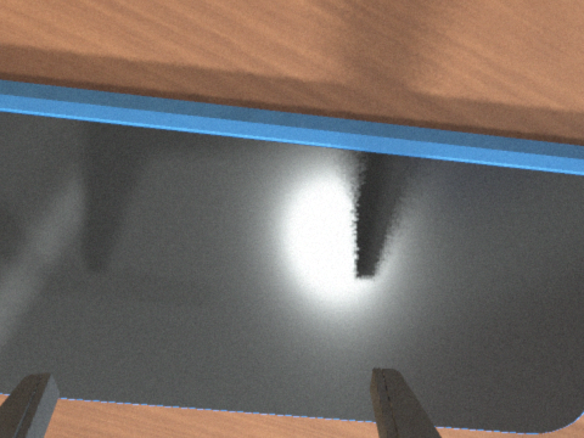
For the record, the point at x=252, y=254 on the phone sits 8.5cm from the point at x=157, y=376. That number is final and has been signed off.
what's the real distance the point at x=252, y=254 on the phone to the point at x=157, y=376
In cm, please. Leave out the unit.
8.5
